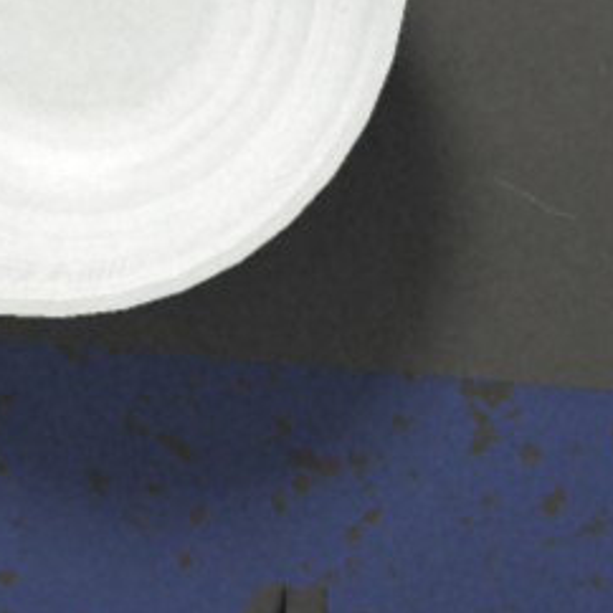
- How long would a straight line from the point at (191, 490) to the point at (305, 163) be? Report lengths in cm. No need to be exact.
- 8cm
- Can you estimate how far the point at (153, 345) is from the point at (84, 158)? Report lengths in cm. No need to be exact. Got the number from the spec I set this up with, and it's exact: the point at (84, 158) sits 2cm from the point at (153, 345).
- 2cm
